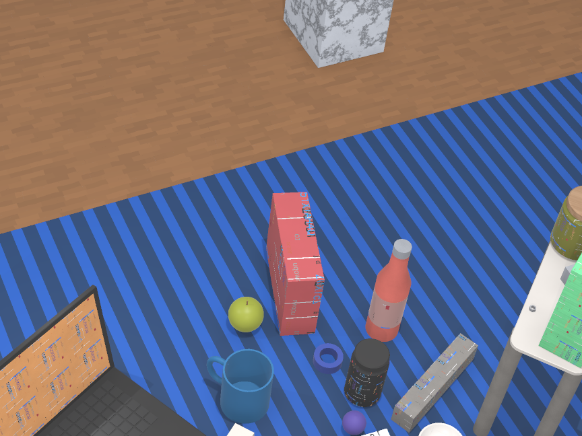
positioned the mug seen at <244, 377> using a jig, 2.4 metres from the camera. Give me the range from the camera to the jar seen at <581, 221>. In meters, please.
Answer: 2.21 metres
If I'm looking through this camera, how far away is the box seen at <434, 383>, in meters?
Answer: 2.41 metres
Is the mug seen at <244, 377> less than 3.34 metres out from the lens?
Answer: yes
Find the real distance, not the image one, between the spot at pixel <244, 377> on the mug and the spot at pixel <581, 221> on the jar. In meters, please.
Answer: 0.8 metres
